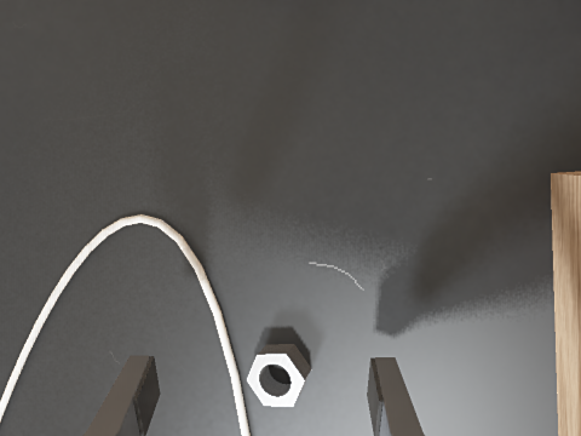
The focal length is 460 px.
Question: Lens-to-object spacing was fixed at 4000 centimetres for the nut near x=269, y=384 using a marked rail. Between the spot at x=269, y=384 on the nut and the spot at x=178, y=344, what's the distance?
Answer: Around 4.2 centimetres, point to point.

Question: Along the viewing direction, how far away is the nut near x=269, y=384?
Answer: It looks closer to 17.3 centimetres, so I'd double-check that 4000 centimetres.

